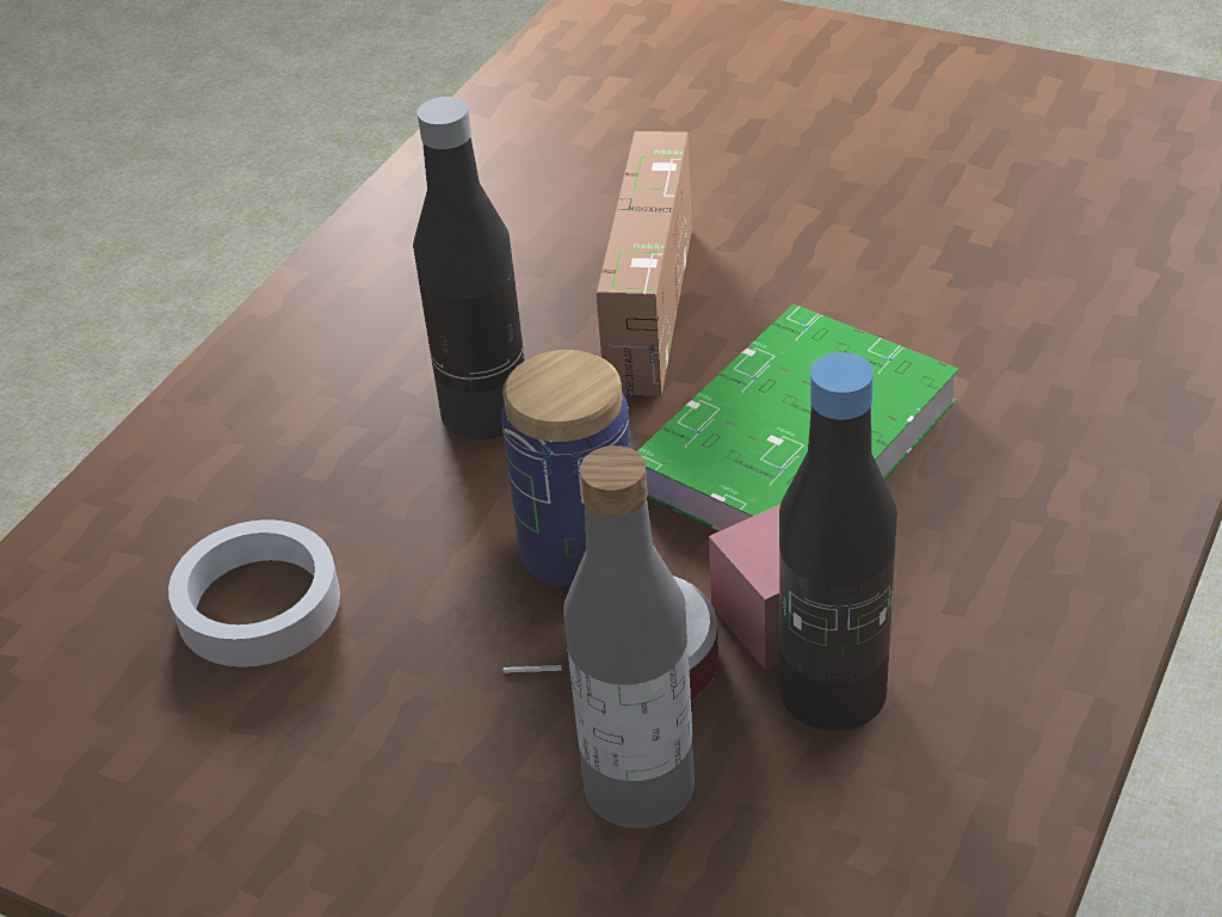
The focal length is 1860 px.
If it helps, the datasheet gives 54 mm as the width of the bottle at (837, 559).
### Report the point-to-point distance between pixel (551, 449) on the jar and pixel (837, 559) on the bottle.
around 174 mm

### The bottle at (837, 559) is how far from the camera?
around 861 mm

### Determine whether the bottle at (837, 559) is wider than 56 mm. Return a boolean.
false

